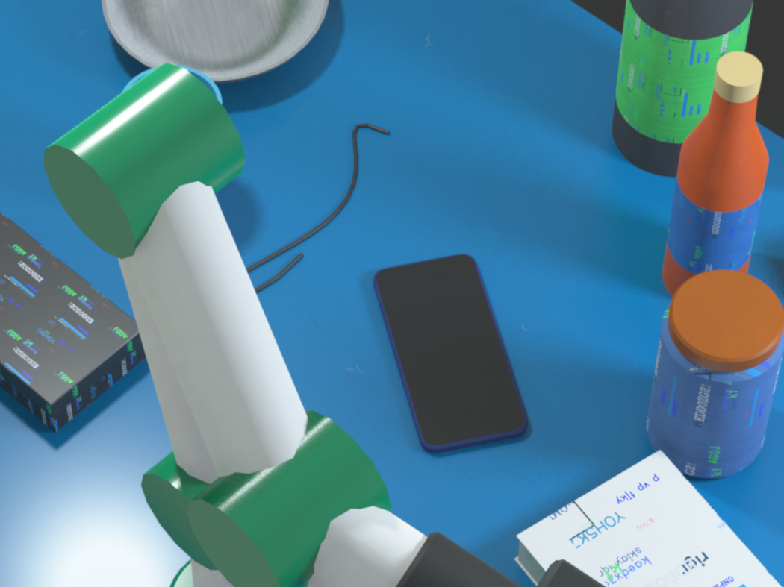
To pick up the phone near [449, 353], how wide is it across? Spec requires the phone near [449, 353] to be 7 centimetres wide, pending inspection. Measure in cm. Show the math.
Depth: about 197.0 cm
Opposite edges: (397, 368), (500, 337)
Apparent size = sqrt((500 - 397)^2 + (368 - 337)^2) = 108 px
Focal length: about 2780 px
Physical size = depth * apparent size / focal length = 197.0 * 108 / 2780 = 7.7 cm
